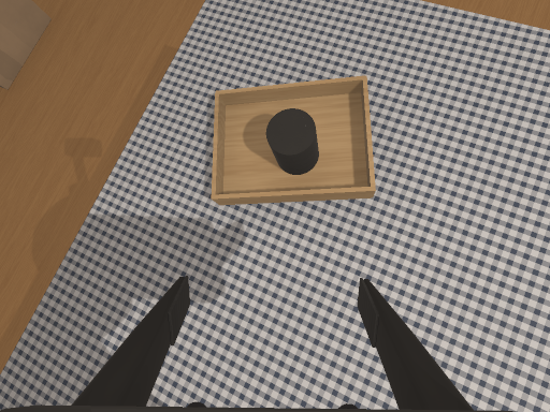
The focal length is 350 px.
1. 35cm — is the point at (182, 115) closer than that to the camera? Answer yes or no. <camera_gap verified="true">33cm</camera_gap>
yes
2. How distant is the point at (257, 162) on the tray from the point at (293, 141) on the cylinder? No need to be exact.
~6cm
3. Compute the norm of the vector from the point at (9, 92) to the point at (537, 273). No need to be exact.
~151cm
